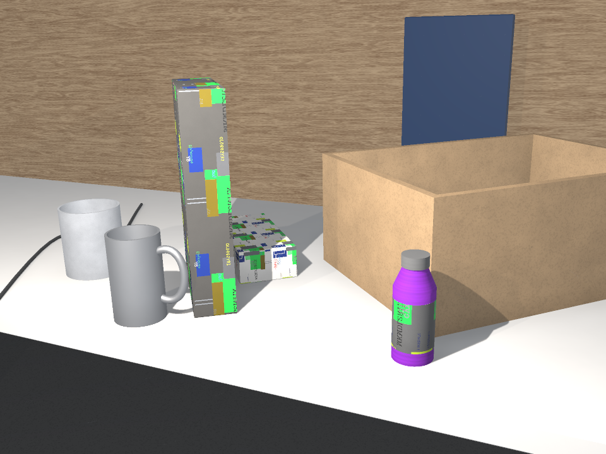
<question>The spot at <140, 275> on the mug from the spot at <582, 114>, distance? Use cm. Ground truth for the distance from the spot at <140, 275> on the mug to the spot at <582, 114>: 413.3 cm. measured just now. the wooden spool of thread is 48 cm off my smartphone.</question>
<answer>413.3 cm</answer>
